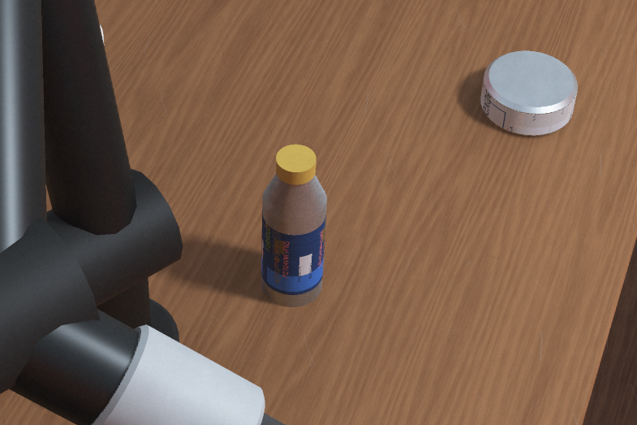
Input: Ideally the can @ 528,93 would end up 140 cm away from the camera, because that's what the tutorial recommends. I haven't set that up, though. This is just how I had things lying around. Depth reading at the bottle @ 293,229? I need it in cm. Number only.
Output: 116.9
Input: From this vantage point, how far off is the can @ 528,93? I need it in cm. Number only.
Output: 137.2
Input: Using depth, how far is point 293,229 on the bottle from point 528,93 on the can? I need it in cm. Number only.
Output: 31.3
